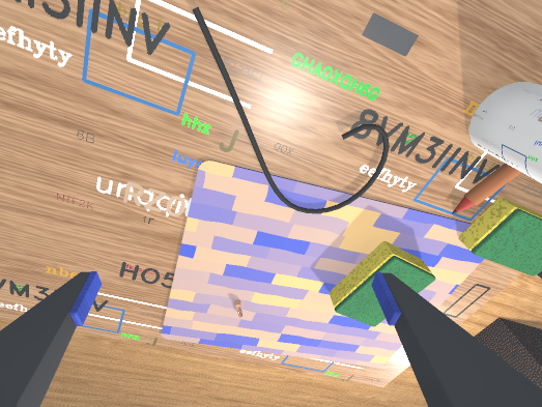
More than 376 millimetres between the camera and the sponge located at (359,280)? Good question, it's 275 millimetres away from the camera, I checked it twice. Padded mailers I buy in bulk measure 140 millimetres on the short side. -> No
